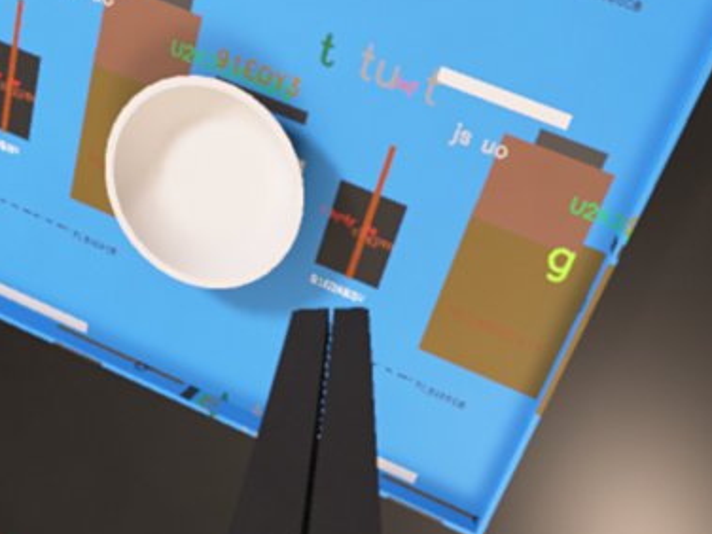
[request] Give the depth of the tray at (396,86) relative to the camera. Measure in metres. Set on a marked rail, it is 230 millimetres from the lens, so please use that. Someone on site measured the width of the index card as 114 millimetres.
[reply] 0.23
